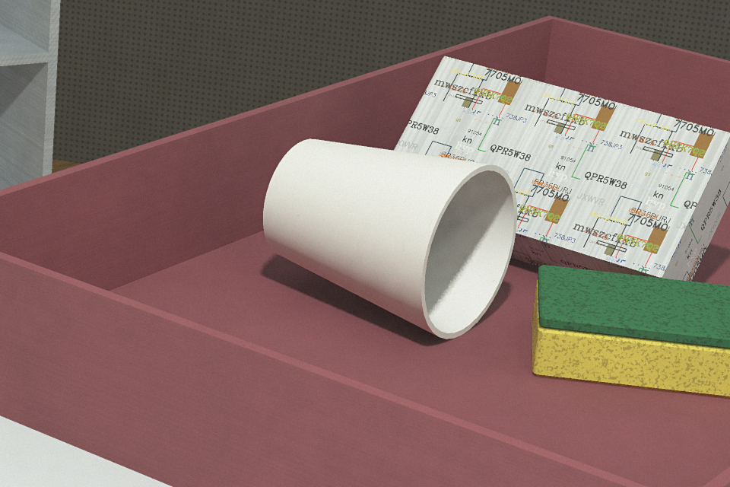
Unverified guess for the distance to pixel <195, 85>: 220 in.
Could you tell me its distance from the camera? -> 163.9 in.
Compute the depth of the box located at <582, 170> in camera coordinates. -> 48.1 in.
